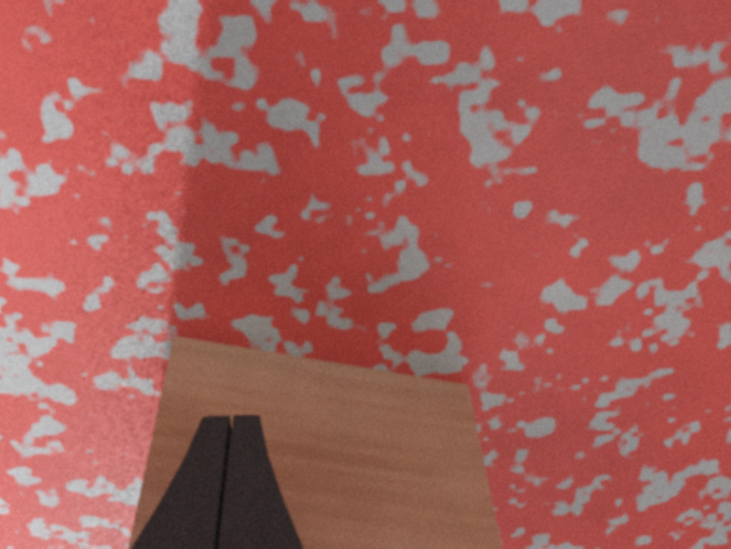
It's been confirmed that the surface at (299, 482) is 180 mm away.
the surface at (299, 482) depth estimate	180 mm.
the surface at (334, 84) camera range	171 mm.
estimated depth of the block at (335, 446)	191 mm.
